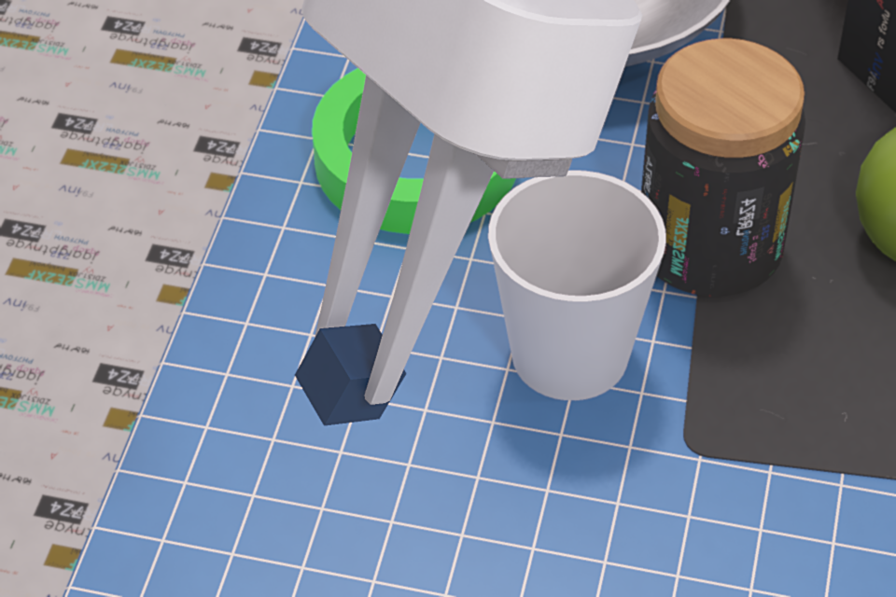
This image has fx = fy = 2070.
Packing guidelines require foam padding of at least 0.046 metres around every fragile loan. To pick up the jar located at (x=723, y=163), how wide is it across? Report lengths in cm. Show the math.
Depth ~ 97.1 cm
Endpoints: (644, 156), (795, 178)
Size in the image = sqrt((795 - 644)**2 + (178 - 156)**2) = 153 px
True size = depth * size in the image / focal length = 97.1 * 153 / 2070 = 7.2 cm
